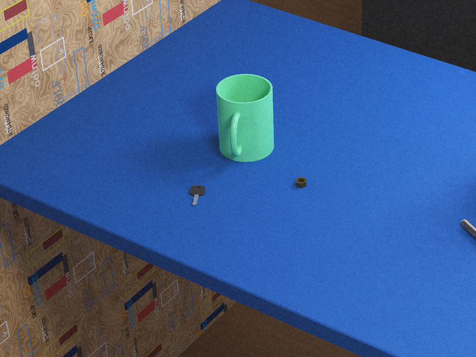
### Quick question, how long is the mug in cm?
Approx. 14 centimeters

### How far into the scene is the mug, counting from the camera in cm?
Approx. 194 centimeters

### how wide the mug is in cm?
Approx. 9 centimeters

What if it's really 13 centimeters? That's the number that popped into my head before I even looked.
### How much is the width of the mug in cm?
Approx. 9 centimeters

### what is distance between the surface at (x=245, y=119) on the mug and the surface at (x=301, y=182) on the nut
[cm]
Approx. 13 centimeters

